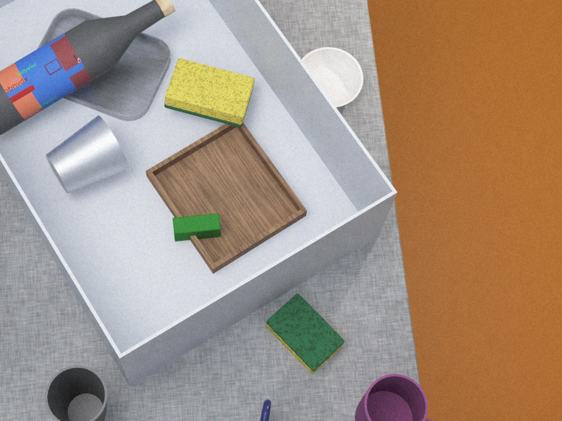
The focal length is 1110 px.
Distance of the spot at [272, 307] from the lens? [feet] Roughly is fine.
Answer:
5 ft
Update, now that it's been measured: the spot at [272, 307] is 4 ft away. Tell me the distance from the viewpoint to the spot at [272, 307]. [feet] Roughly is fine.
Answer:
4 ft
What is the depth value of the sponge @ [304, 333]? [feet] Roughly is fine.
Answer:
4 ft
